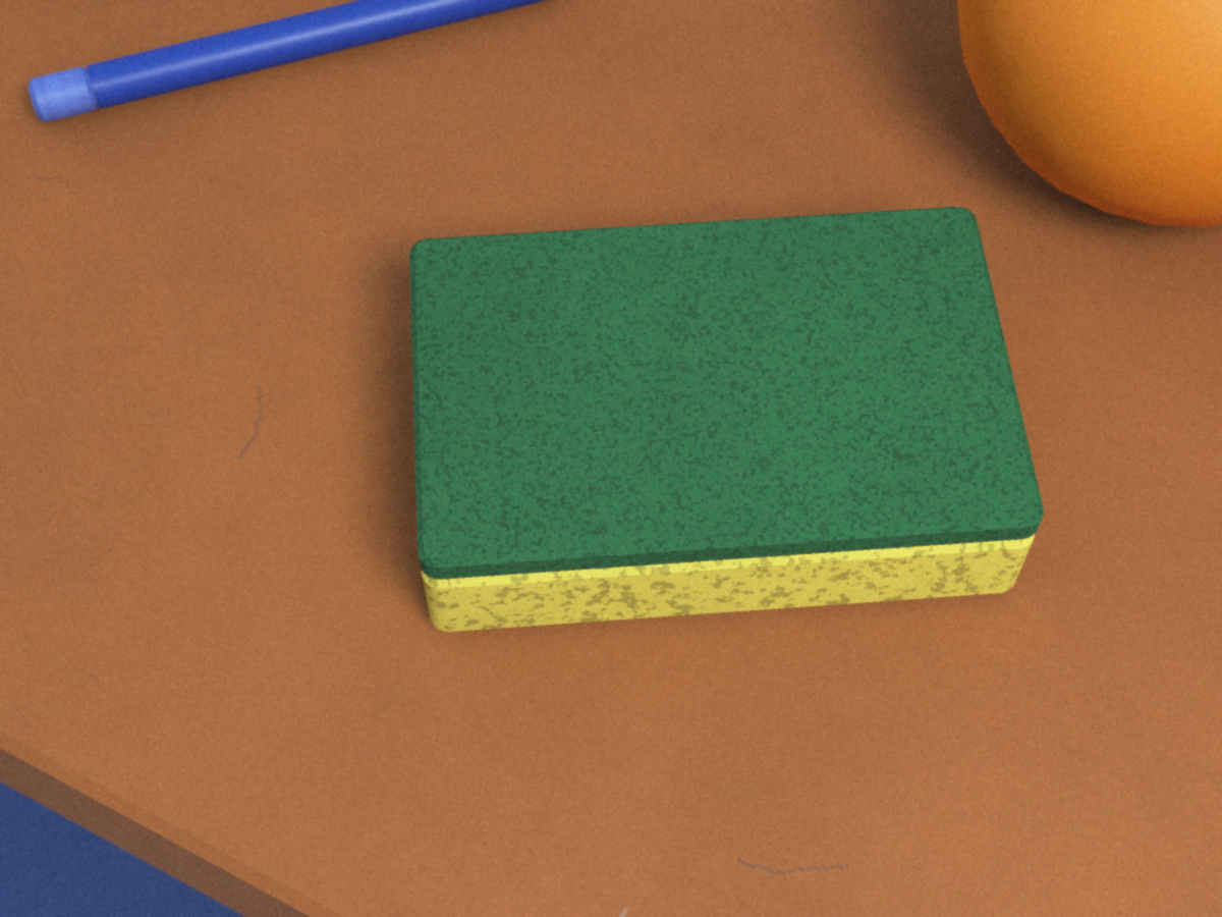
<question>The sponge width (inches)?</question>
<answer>approx. 3 in</answer>
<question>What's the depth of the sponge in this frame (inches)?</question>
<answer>approx. 11 in</answer>
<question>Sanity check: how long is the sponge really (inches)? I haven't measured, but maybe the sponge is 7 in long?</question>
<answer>approx. 4 in</answer>
